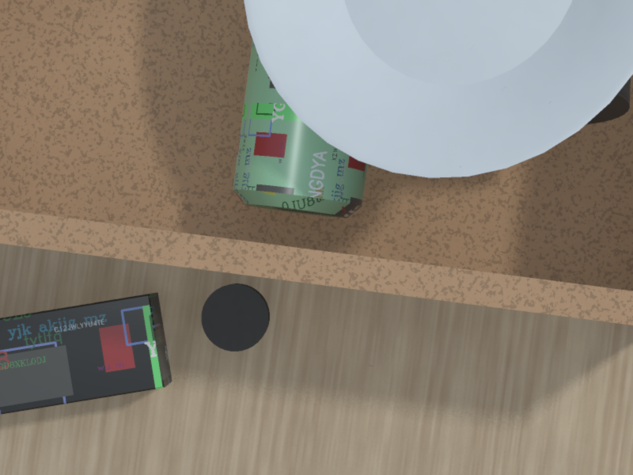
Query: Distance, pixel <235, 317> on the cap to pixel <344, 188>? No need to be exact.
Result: Estimated: 3 in.
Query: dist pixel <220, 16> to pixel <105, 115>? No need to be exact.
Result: They're about 3 in apart.
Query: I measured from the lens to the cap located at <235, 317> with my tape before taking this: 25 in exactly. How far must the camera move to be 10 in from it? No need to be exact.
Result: That comes to 15 in.
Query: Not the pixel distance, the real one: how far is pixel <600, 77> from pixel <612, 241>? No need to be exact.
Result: I get 6 in.
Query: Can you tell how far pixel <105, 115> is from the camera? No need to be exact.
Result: 26 in from the camera.
